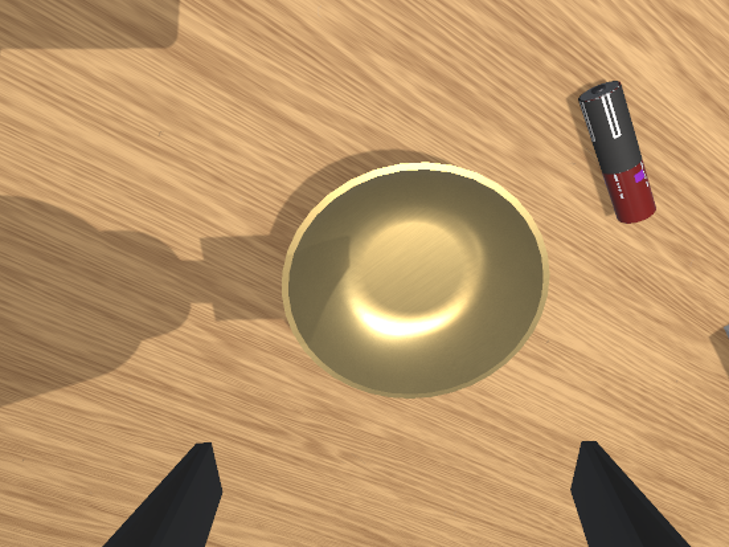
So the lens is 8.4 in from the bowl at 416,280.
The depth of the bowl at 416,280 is 8.4 in.
